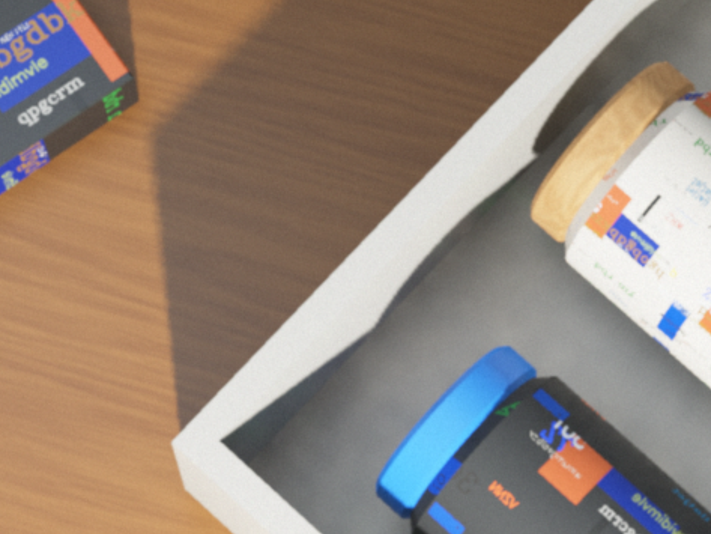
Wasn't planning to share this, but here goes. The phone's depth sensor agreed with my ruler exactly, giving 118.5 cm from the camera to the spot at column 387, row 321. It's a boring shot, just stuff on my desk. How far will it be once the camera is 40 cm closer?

That would be 78.5 cm.

